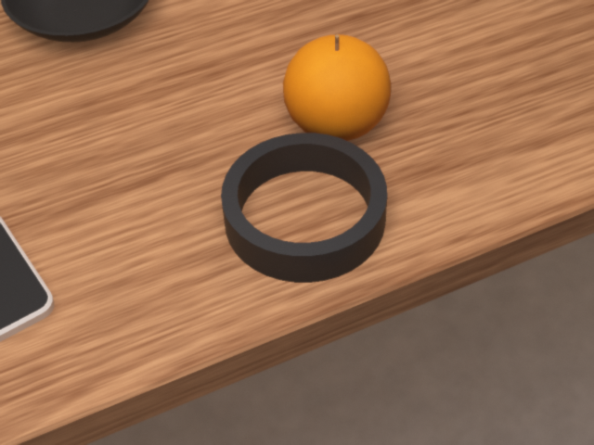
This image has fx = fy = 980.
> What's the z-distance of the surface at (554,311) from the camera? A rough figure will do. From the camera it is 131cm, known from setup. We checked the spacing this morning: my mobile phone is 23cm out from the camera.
131cm
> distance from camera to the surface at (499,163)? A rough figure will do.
Approximately 49cm
